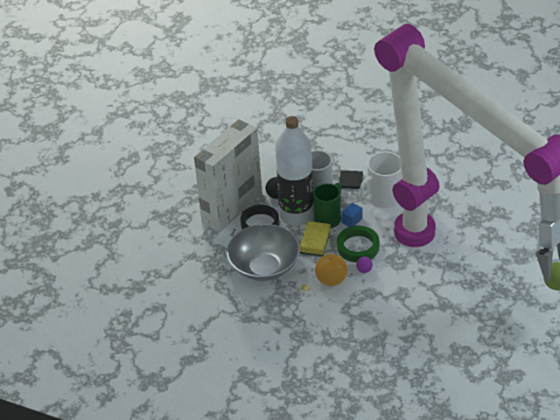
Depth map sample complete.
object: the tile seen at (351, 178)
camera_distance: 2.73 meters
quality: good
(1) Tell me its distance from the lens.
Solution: 2.73 meters
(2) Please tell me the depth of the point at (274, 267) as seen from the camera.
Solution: approx. 2.57 meters
